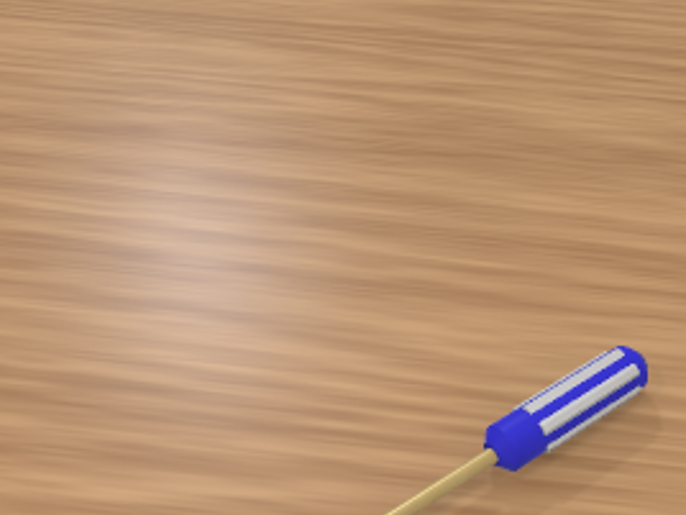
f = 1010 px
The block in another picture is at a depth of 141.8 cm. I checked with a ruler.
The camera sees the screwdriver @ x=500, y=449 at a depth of 19.8 cm.
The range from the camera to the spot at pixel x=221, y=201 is 26.4 cm.
